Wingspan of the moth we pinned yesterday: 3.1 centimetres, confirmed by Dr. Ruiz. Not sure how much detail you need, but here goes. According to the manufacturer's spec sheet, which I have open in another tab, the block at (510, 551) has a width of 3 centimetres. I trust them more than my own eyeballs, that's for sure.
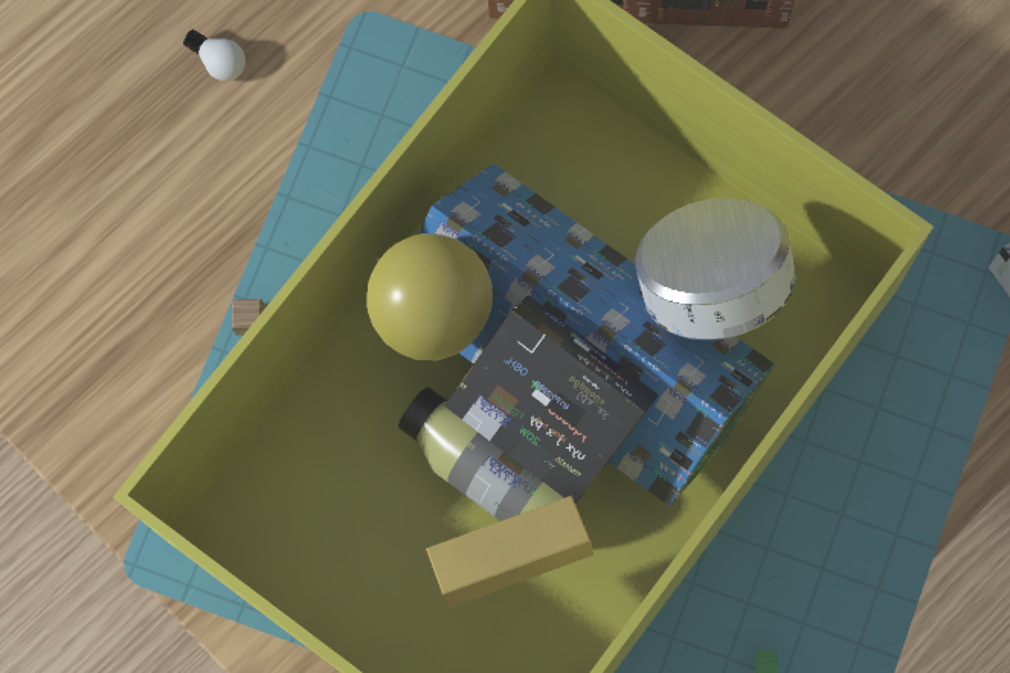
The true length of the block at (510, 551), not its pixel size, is 7 centimetres.
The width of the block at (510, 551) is 3 centimetres.
